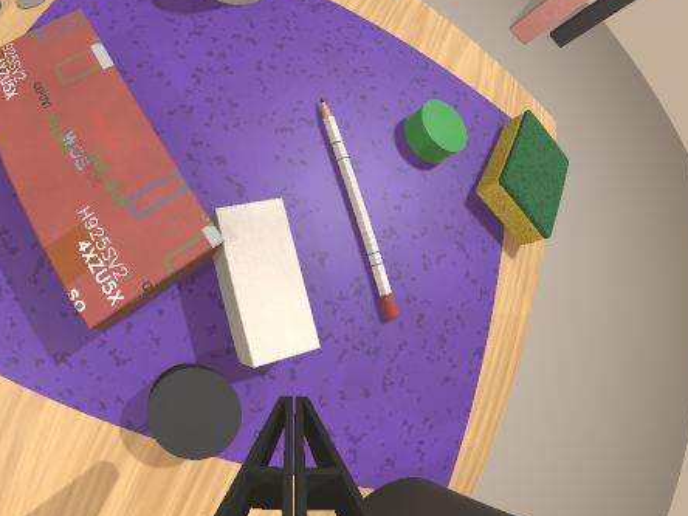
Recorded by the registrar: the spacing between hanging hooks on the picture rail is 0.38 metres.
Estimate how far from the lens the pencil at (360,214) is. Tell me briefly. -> About 0.22 metres from the camera.
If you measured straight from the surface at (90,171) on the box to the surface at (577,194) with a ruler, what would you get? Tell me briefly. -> Roughly 2.24 metres in a straight line.
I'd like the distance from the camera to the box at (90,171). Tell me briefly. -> 0.12 metres or so.
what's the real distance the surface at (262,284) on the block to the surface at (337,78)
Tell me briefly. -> approx 0.15 metres
